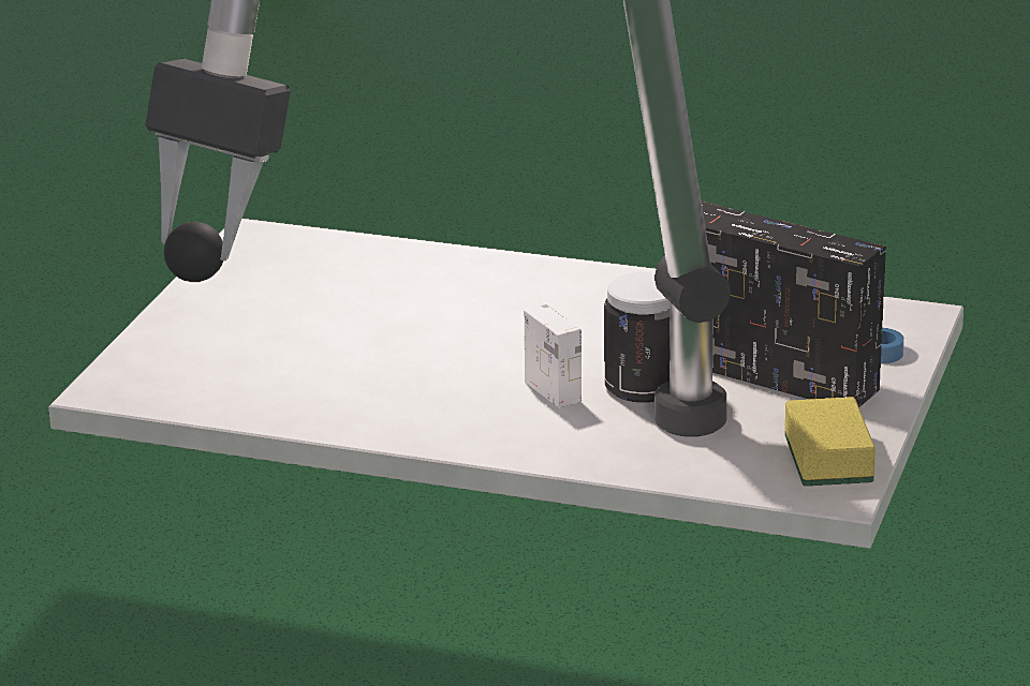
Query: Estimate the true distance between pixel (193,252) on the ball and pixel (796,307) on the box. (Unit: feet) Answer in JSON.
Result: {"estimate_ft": 2}
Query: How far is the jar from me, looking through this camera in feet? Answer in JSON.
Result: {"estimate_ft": 10}
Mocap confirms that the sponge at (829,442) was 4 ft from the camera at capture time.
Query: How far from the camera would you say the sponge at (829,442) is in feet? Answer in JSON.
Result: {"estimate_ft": 4}
